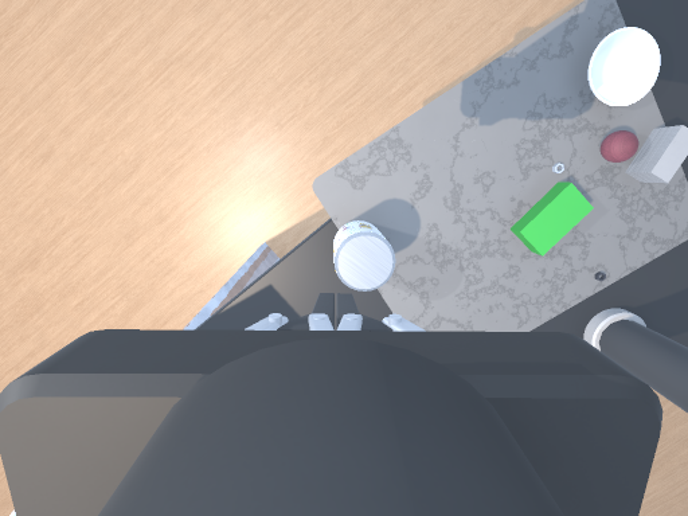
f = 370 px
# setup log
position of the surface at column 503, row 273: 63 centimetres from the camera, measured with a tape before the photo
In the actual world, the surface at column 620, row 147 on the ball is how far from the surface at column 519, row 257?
21.4 centimetres.
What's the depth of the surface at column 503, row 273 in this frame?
63 centimetres.
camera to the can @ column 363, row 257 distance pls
48.7 centimetres.
